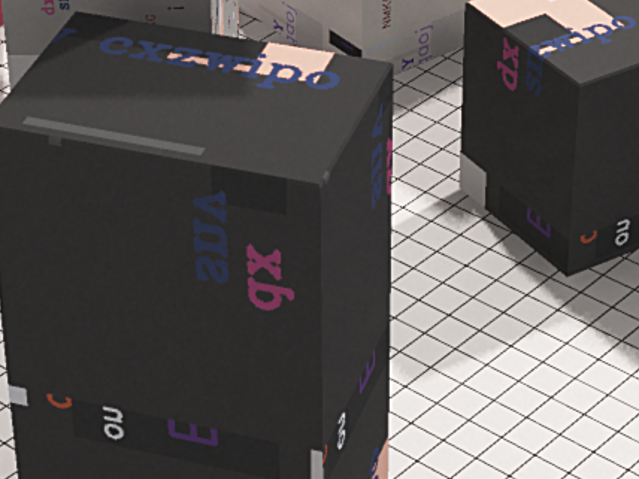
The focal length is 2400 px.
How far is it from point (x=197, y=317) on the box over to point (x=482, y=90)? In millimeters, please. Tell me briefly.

I'd say 242mm.

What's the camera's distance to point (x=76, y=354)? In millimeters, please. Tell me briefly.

Maybe 667mm.

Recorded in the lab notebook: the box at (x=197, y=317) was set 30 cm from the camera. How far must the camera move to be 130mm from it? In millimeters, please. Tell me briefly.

It works out to 170mm.

